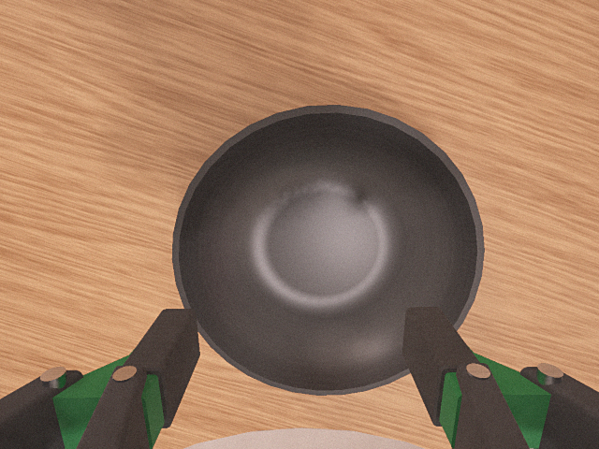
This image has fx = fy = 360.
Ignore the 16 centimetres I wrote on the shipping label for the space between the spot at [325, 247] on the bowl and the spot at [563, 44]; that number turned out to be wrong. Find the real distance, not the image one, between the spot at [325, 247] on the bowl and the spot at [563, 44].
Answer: 14 centimetres
